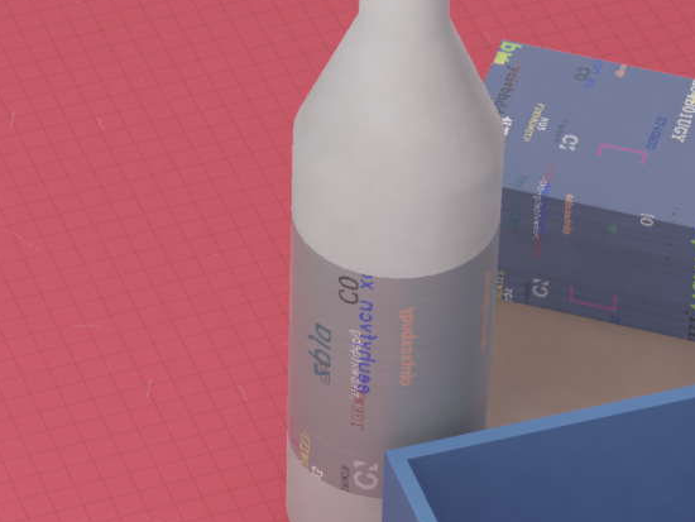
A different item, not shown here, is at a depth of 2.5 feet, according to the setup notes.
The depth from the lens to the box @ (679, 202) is 5.5 feet.
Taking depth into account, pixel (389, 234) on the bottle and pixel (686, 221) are 0.7 feet apart.
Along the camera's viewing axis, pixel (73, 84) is 6 feet out.
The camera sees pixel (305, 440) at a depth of 5.2 feet.
